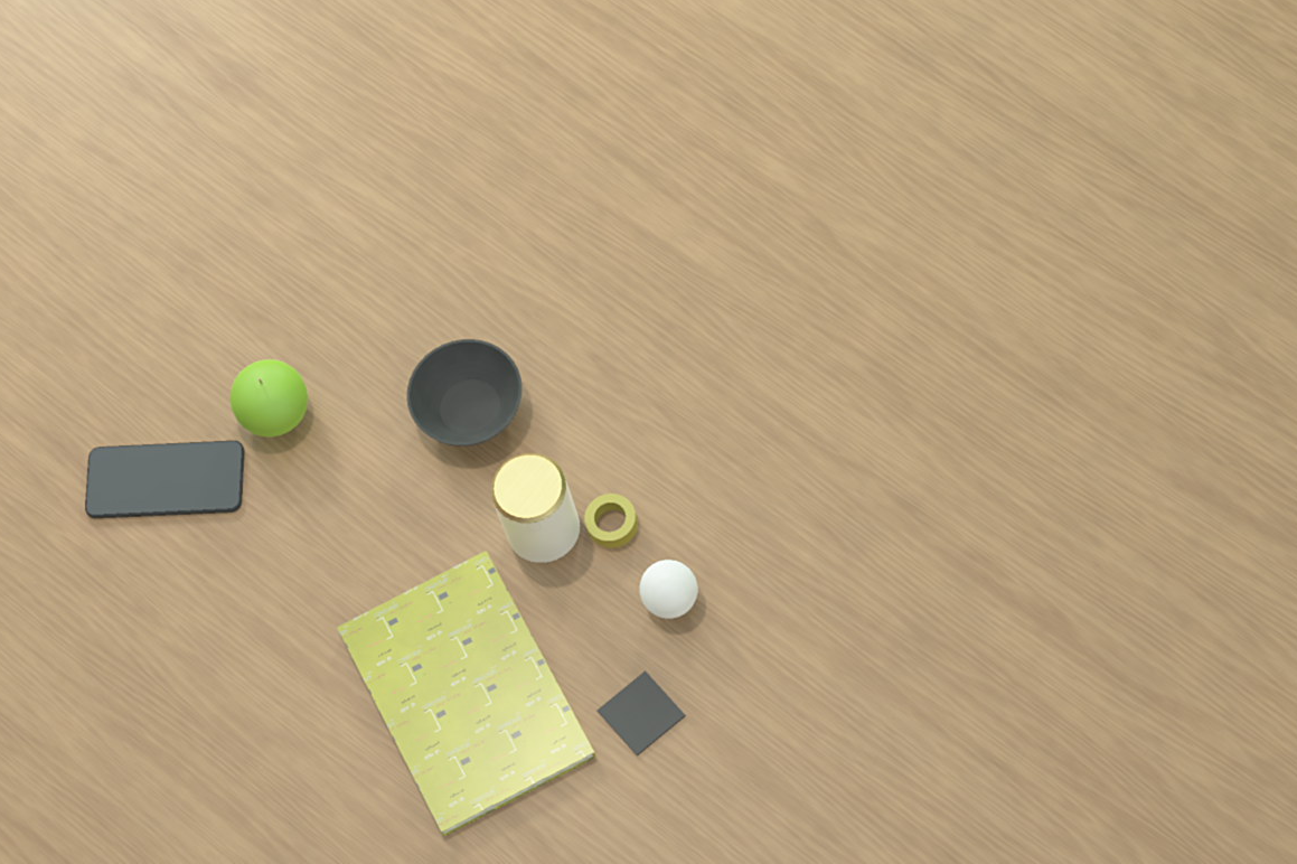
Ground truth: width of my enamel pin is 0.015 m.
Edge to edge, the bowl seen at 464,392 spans 0.11 m.
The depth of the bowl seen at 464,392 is 3.82 m.
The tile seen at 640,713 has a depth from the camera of 3.65 m.
